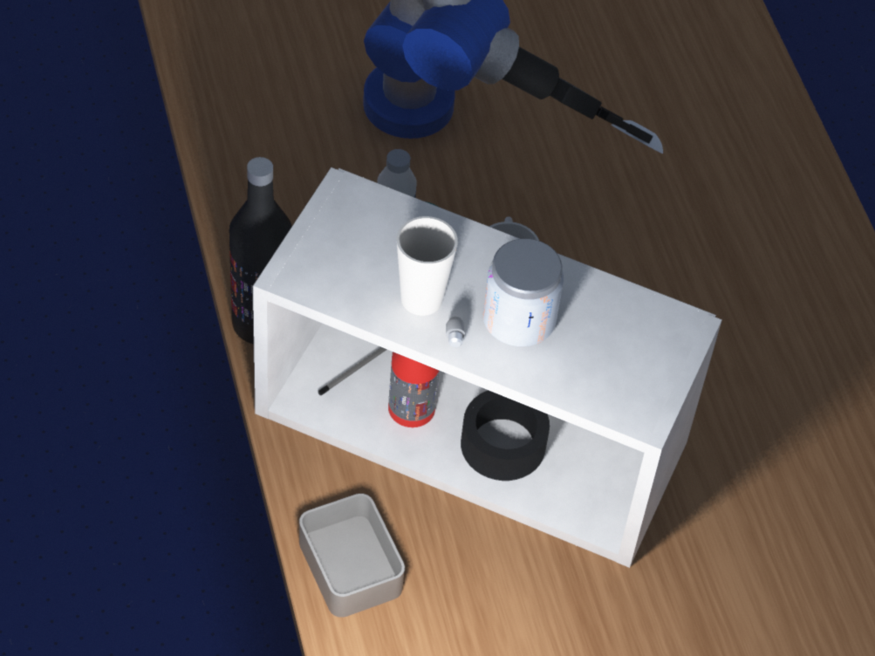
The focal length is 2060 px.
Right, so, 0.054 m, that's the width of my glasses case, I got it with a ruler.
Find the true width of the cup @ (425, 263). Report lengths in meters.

0.06

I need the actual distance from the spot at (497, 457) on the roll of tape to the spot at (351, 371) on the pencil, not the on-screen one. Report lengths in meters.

0.24

